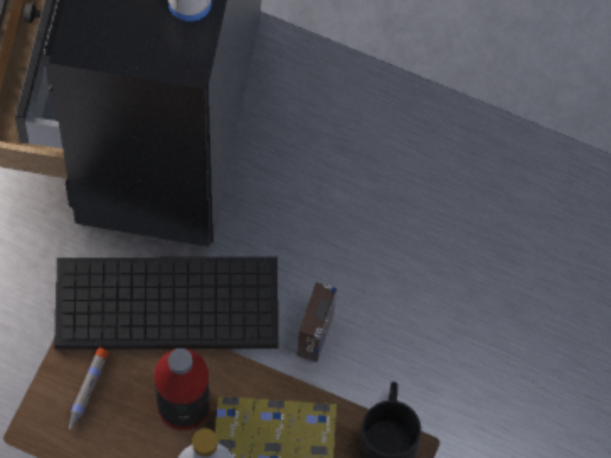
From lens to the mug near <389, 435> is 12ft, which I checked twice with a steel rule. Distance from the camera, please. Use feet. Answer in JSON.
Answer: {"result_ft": 12}
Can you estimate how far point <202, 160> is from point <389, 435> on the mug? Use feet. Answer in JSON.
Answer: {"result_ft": 1.8}
